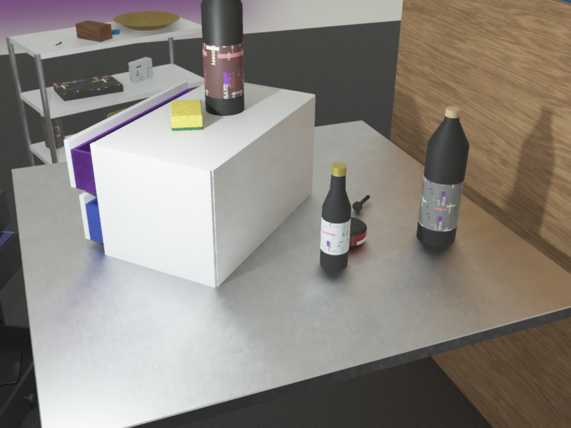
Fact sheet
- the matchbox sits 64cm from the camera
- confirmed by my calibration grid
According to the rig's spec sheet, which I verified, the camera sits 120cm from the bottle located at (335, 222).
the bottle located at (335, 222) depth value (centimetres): 120
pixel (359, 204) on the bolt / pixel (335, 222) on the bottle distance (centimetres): 25
